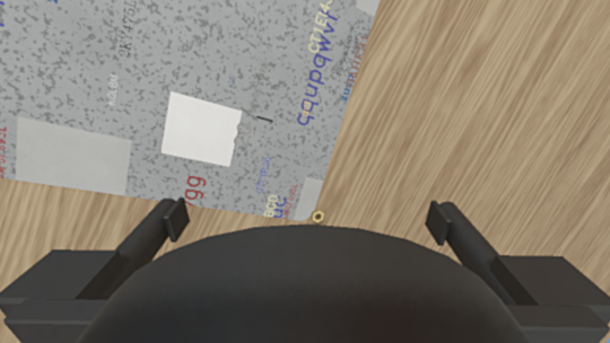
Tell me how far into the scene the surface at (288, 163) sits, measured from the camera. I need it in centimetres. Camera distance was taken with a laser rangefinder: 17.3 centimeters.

17.3 centimeters

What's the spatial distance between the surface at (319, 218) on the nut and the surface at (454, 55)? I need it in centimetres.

approx. 15 centimeters

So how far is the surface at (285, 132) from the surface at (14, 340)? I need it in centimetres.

approx. 20.6 centimeters

